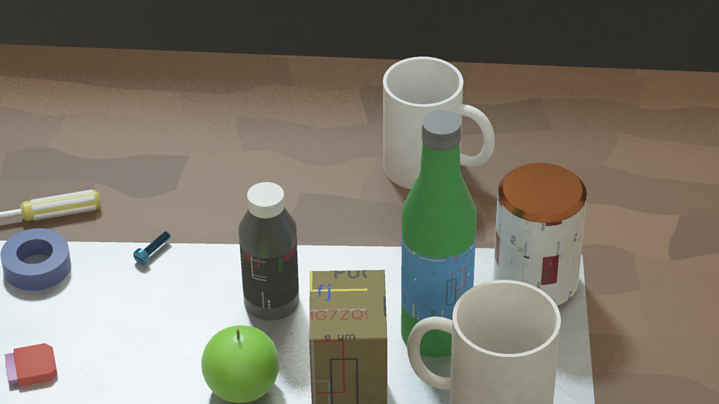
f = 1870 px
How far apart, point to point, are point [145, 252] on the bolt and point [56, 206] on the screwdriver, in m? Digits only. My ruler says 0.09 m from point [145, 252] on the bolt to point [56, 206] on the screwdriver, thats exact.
0.09

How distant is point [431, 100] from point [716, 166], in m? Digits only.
0.23

